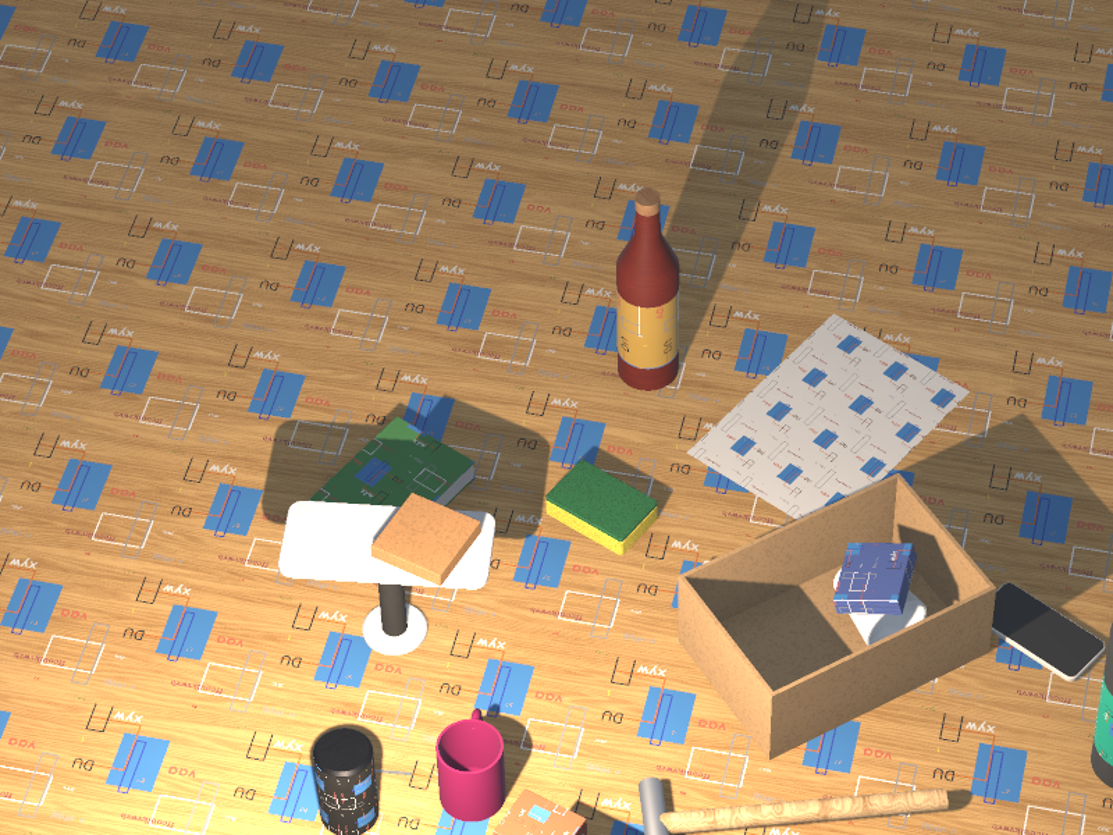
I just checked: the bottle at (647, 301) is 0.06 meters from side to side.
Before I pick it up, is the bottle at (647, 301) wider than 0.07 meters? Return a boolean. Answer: False
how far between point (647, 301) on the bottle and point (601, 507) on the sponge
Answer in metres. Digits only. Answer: 0.21
